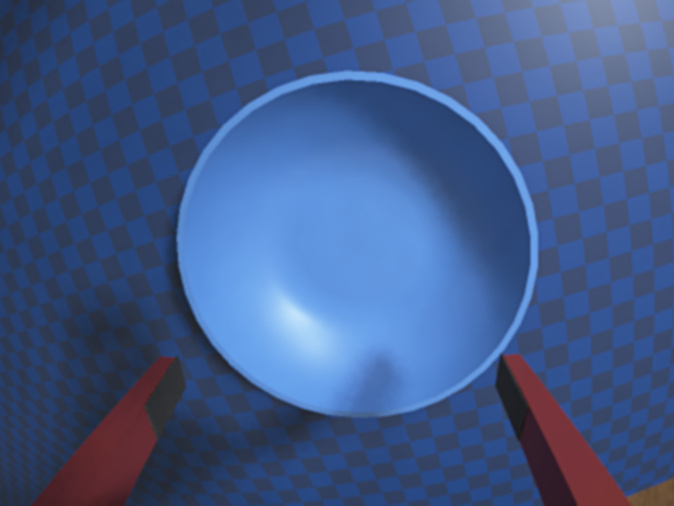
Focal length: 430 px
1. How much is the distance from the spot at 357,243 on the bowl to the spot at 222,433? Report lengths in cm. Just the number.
15.2
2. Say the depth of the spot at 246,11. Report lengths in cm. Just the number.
17.3
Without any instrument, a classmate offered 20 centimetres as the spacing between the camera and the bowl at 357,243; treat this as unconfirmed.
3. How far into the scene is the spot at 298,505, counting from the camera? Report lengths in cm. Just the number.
26.3
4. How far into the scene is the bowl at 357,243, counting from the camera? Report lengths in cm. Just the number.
19.6
